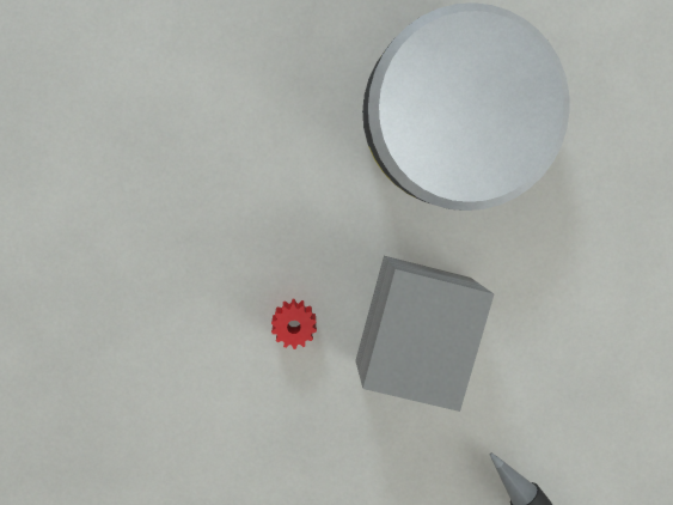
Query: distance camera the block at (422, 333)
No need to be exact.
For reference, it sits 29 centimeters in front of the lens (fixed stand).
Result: 29 centimeters
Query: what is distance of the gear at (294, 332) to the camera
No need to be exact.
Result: Roughly 32 centimeters
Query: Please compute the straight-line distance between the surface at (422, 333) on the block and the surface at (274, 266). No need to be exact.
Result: Roughly 8 centimeters
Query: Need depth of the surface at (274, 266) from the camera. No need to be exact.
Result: Roughly 32 centimeters
